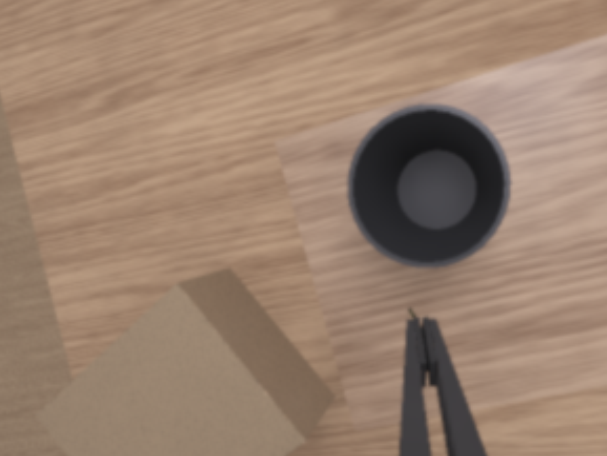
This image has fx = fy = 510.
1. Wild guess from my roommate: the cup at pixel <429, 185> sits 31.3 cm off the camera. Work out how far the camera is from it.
33.9 cm.
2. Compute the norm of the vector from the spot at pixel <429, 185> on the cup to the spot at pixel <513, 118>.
7 cm.
